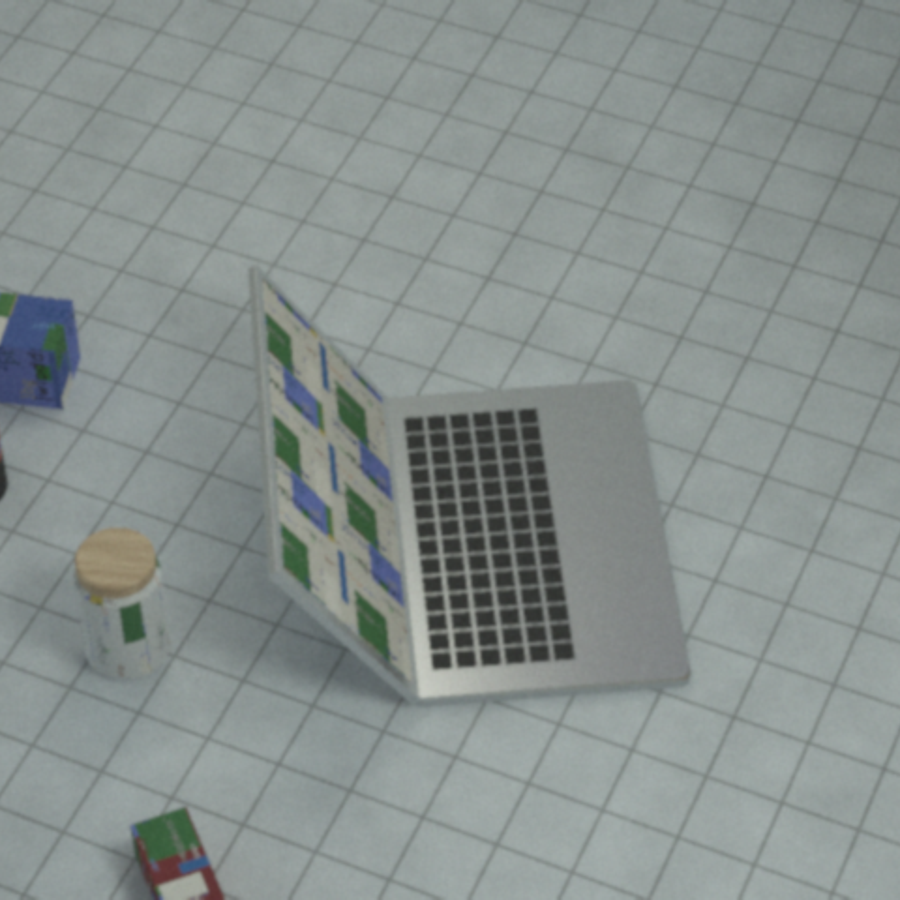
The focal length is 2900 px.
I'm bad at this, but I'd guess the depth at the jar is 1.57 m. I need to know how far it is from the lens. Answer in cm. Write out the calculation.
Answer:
Physical size ≈ 6.3 cm
Edges: (79, 608), (163, 597)
Size in the image = √((163 − 79)² + (608 − 597)²) = 85 px
Depth = focal length × physical size / size in the image = 2900 × 6.3 / 85 = 214.9 cm
